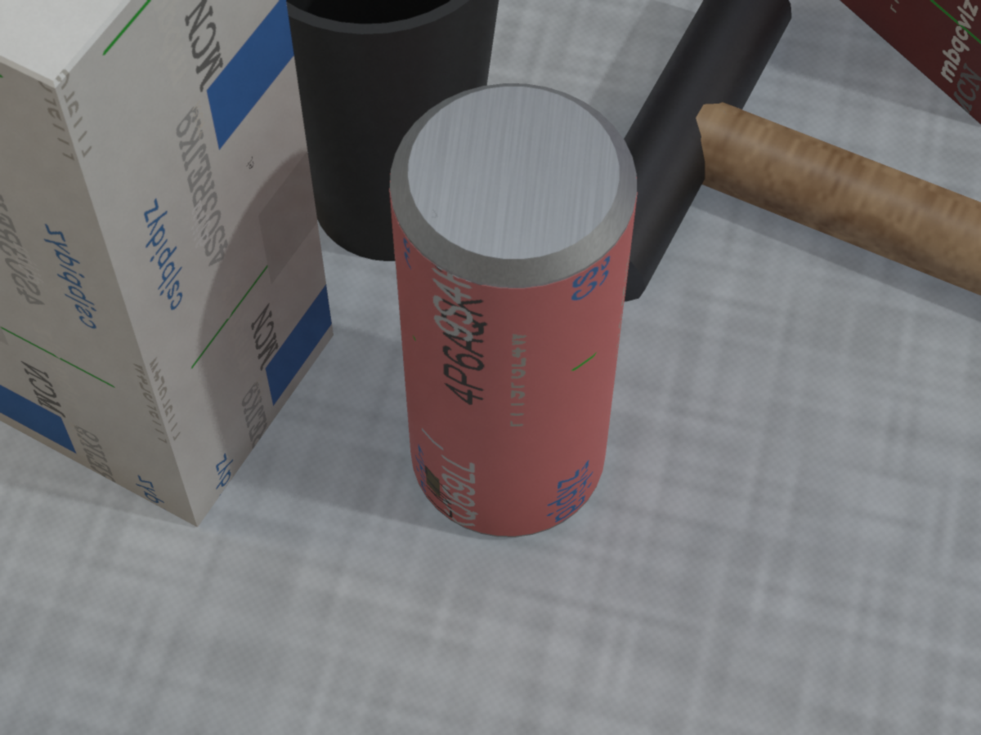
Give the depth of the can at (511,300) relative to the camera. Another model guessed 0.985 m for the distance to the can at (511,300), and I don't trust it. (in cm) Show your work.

Real size ≈ 5.1 cm
Edge pixels: (399, 310), (622, 310)
Apparent size = 622 - 399 = 223 px
Focal length ≈ 1860 px
Depth = focal length × real size / apparent size = 1860 × 5.1 / 223 = 42.5 cm
